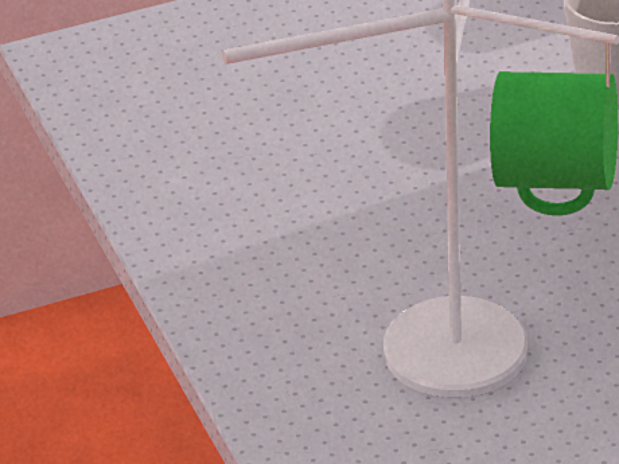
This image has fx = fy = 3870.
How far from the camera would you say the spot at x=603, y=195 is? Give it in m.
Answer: 3.32 metres
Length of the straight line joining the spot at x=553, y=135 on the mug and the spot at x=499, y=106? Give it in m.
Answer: 0.05 metres
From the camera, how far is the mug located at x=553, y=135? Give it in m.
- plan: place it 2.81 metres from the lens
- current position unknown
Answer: 2.87 metres
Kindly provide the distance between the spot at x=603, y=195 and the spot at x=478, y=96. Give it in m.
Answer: 0.18 metres
